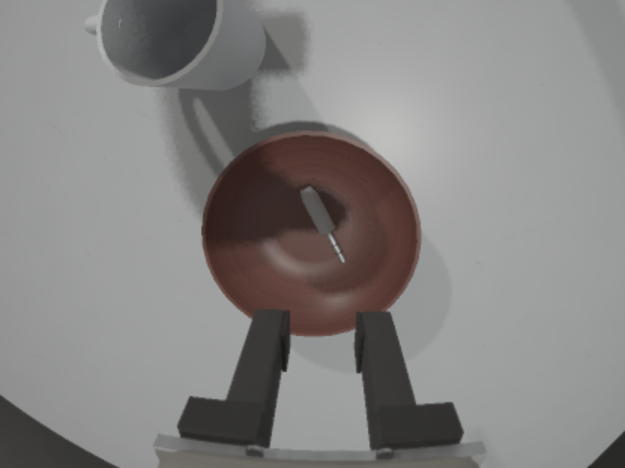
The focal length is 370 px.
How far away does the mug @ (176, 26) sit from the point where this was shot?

23.1 cm

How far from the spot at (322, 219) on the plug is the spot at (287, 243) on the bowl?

4.1 cm

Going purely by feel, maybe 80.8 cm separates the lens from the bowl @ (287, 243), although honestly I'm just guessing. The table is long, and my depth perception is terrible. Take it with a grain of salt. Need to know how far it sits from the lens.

30.3 cm

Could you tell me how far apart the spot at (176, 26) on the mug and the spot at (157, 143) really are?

9.8 cm

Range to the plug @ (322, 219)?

28 cm

